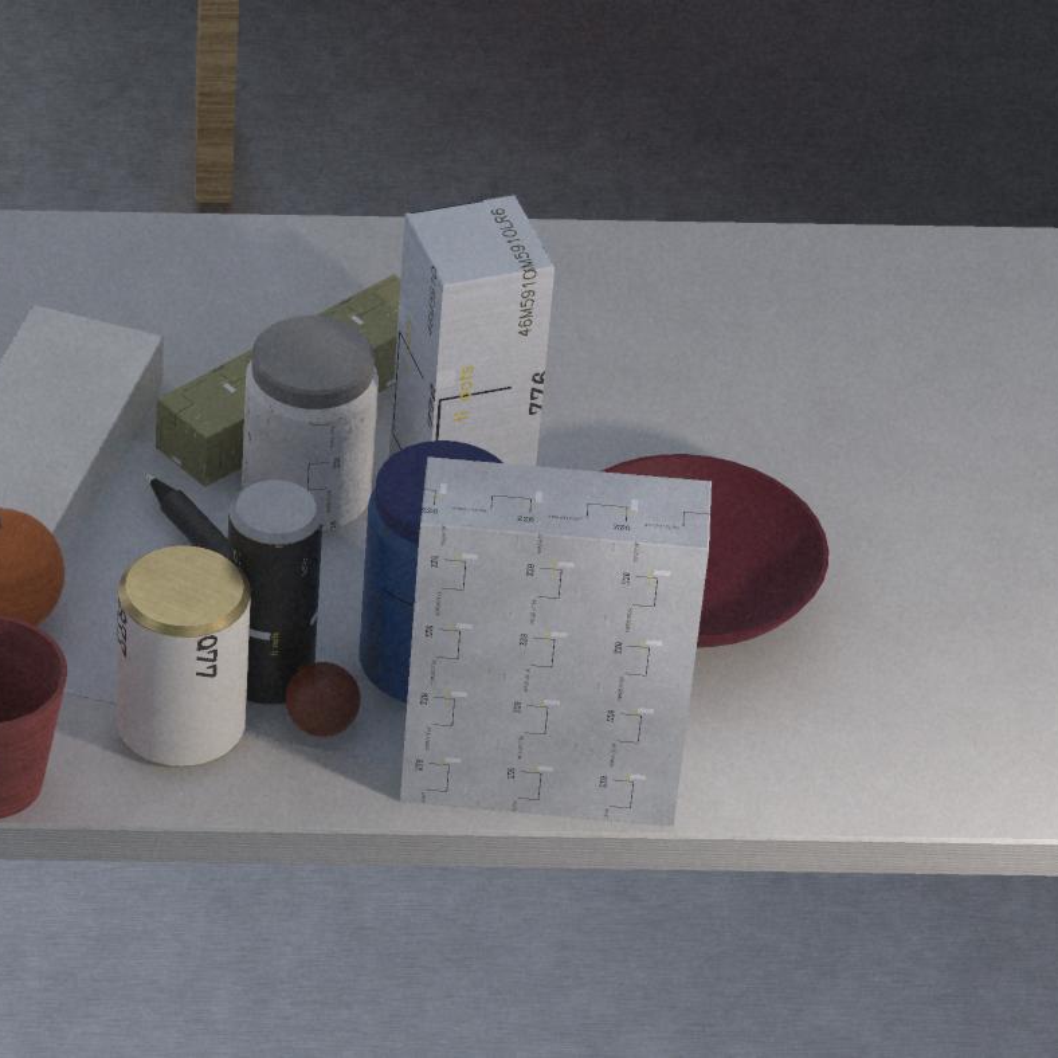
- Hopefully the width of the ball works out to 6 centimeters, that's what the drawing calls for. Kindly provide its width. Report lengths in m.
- 0.04 m.
